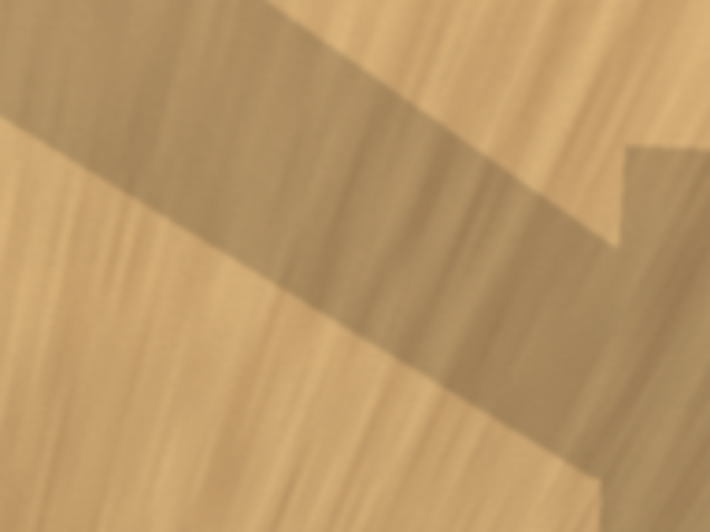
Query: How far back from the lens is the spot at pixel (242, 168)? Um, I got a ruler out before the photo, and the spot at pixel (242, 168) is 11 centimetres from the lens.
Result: 11 centimetres
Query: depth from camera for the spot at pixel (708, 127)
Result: About 10.3 centimetres
